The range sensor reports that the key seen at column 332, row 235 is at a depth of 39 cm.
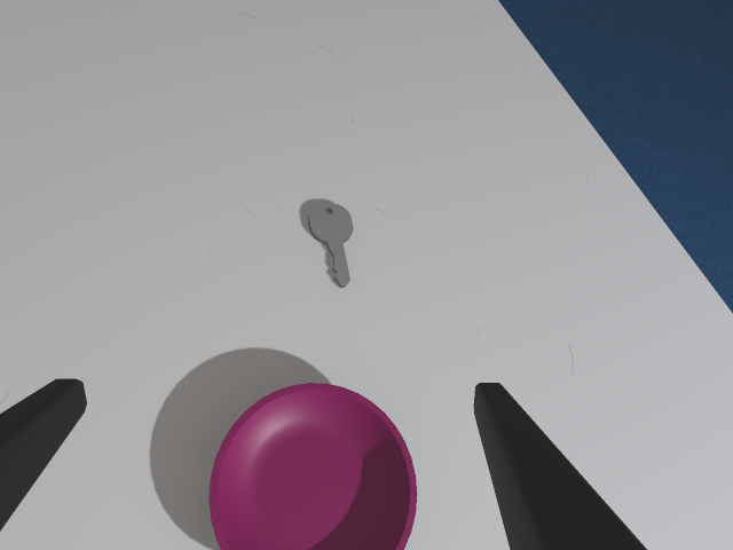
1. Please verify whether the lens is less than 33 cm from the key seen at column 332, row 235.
no
